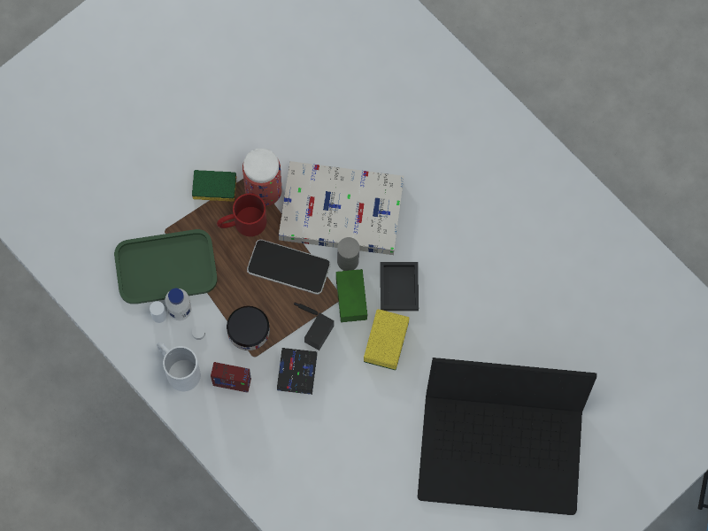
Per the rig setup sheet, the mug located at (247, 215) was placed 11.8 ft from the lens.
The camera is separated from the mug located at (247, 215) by 11.8 ft.
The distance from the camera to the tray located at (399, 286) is 11.7 ft.
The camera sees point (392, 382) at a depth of 11.5 ft.
